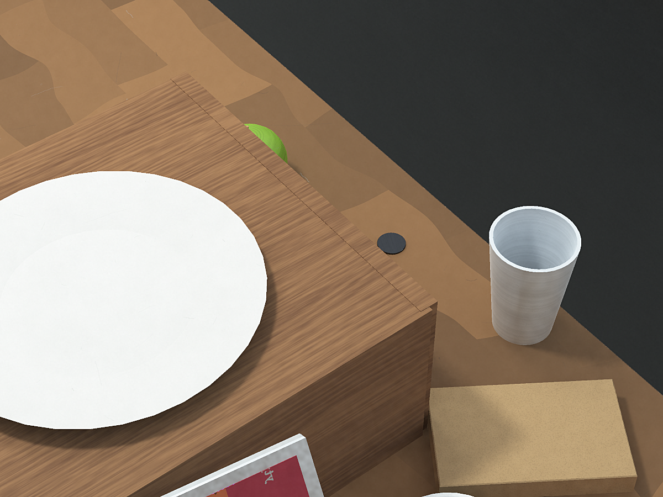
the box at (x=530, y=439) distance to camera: 1020 millimeters
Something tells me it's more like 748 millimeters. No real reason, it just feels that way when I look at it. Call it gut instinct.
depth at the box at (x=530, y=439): 1020 millimeters
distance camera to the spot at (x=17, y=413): 862 millimeters
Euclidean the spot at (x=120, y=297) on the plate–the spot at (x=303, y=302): 128 millimeters
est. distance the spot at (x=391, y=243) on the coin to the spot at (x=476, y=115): 447 millimeters
